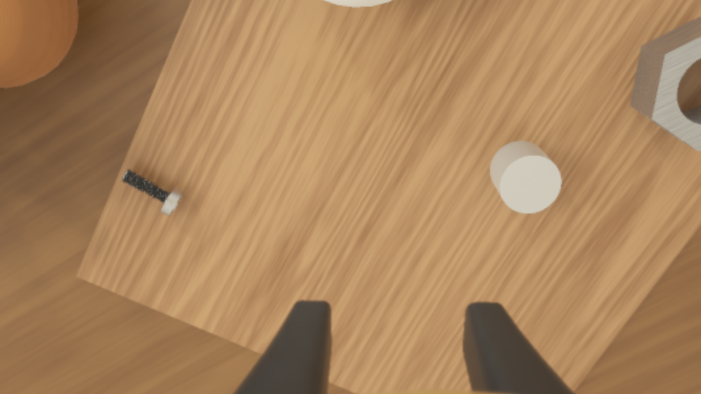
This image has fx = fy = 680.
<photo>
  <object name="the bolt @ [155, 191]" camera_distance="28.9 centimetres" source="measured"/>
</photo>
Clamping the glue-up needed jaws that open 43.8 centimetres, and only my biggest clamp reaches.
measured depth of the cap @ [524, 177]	27.3 centimetres
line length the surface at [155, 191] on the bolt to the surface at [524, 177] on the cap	15.3 centimetres
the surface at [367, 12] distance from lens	27.1 centimetres
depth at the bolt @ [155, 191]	28.9 centimetres
